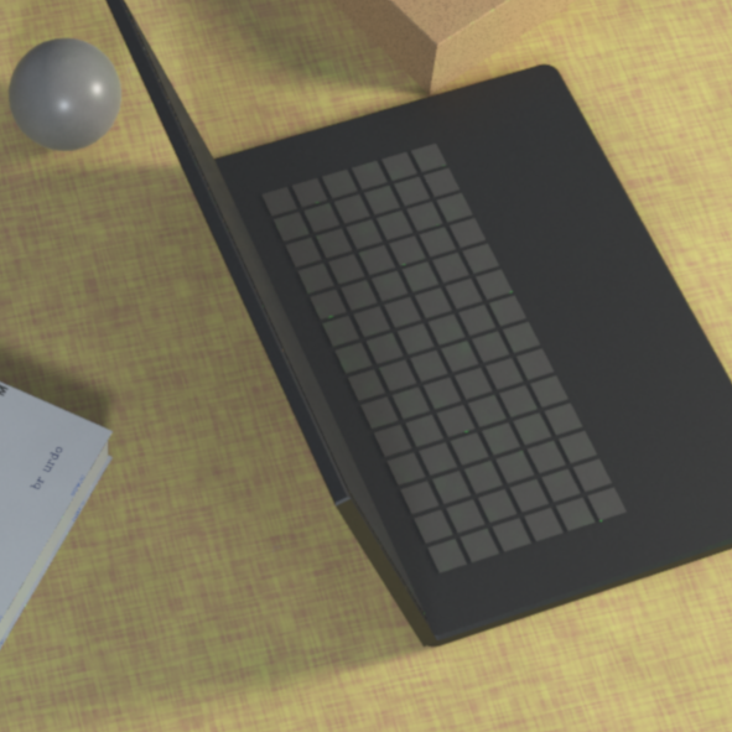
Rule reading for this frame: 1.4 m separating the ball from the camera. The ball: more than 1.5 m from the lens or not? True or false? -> False.
